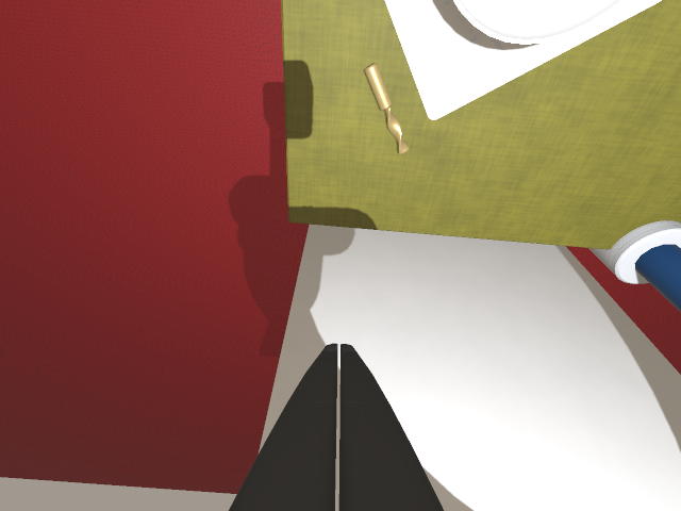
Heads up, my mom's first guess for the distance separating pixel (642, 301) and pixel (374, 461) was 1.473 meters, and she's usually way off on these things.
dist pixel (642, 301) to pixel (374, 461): 1.931 meters
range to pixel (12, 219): 1.268 meters
